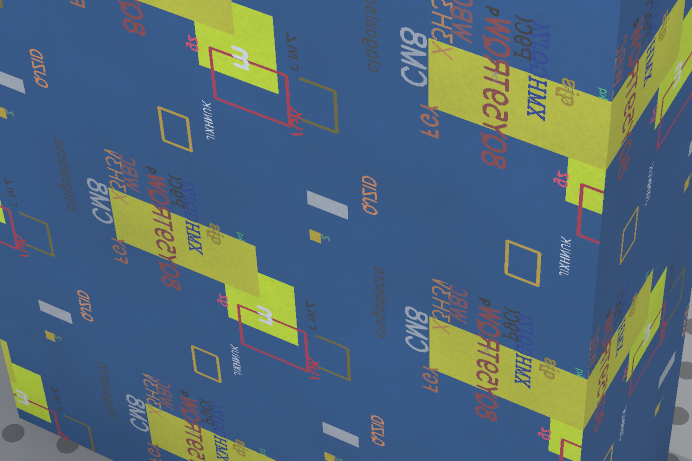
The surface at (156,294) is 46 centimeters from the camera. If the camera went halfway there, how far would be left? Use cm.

23 centimeters

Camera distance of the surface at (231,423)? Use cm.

48.2 centimeters

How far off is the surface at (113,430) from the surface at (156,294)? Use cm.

6.5 centimeters

